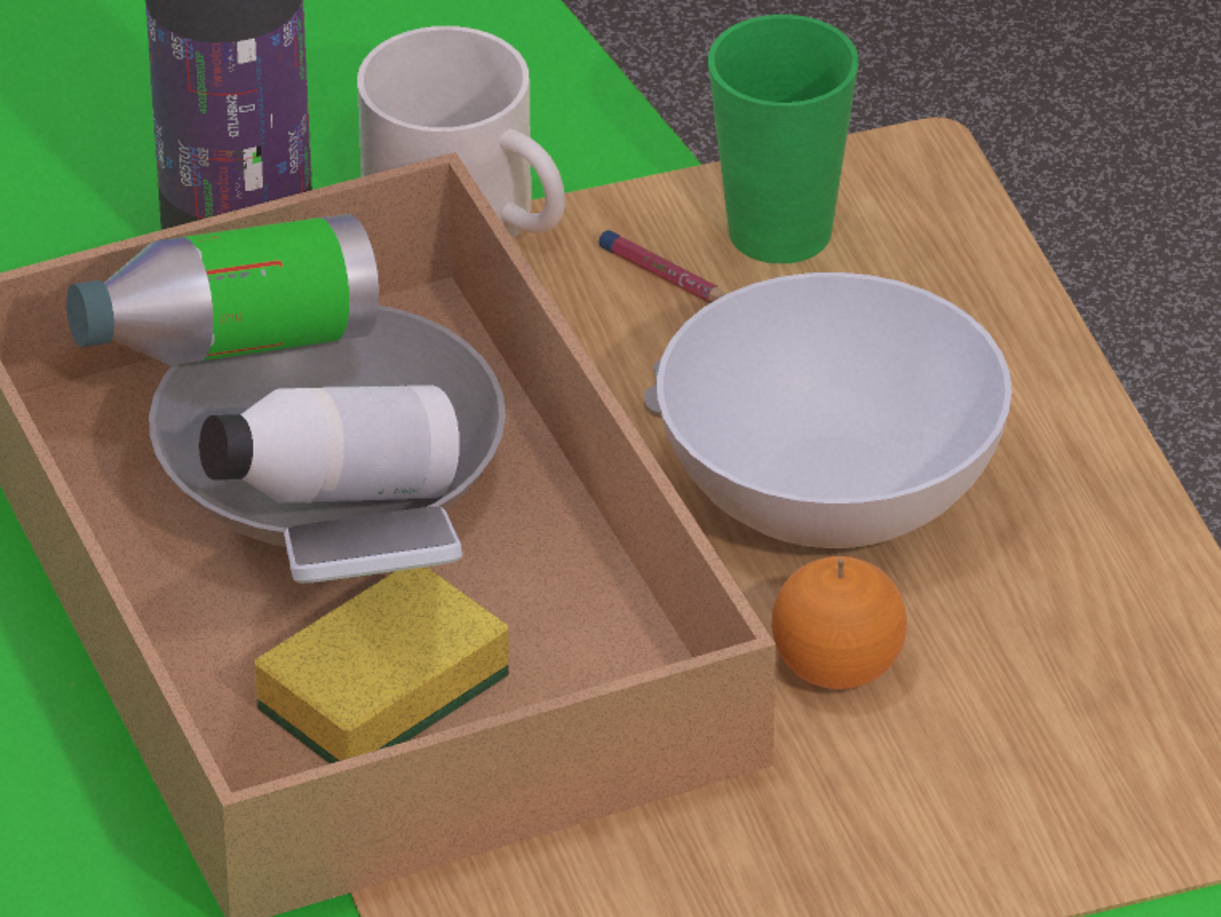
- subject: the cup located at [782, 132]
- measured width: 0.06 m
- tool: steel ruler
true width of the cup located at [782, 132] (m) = 0.06
